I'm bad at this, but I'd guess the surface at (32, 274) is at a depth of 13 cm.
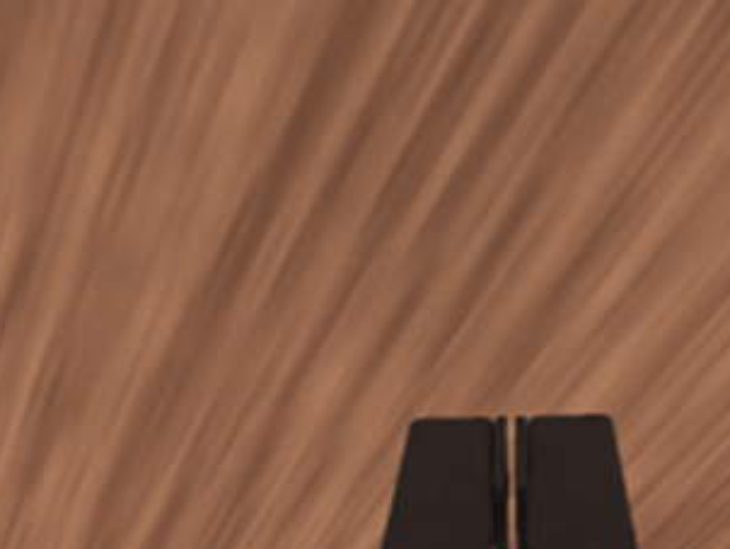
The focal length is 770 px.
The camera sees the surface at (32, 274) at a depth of 16.4 cm.
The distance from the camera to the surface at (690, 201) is 13.3 cm.
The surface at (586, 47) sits 12.2 cm from the camera.
